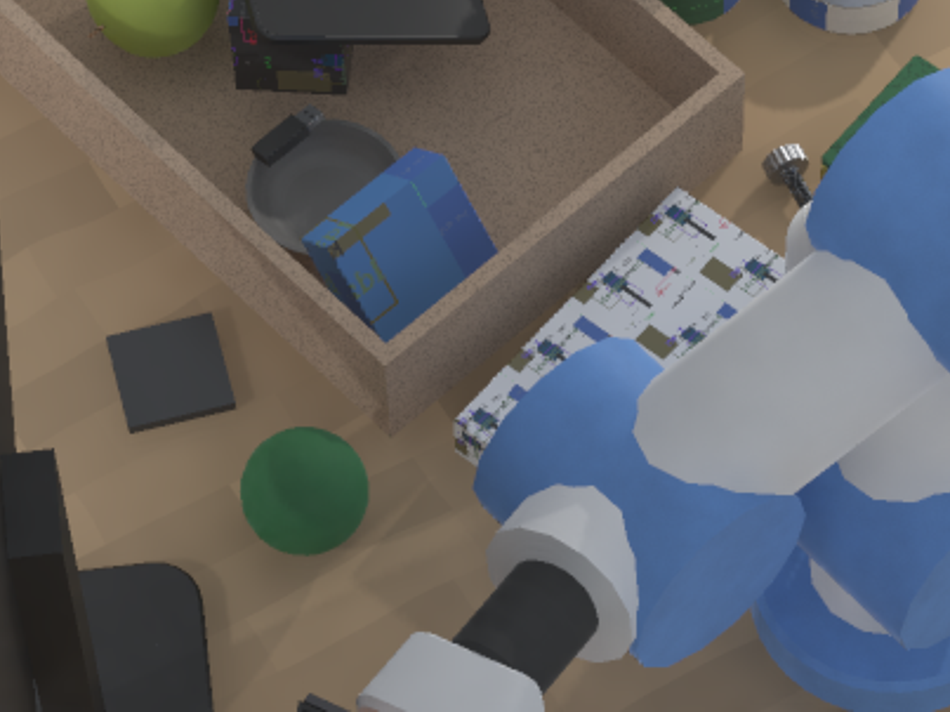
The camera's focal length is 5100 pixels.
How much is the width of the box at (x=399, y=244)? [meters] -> roughly 0.09 m
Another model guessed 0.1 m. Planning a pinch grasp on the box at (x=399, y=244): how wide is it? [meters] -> roughly 0.09 m
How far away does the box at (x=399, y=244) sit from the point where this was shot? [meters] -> roughly 2.68 m
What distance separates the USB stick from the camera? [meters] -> roughly 2.75 m
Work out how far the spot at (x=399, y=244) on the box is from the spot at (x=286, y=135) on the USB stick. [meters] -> roughly 0.11 m
